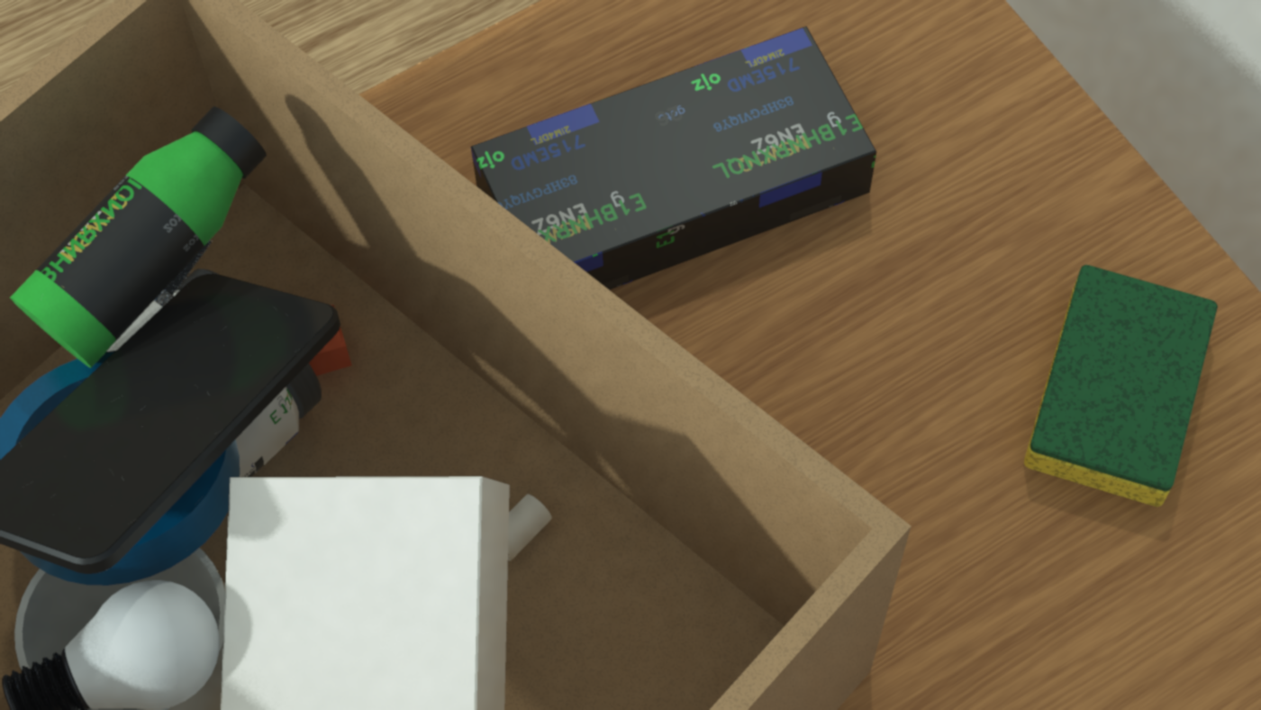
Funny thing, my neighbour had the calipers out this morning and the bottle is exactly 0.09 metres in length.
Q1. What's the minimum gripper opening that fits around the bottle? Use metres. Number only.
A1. 0.03

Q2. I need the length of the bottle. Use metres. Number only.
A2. 0.09

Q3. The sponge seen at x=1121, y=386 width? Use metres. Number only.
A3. 0.05

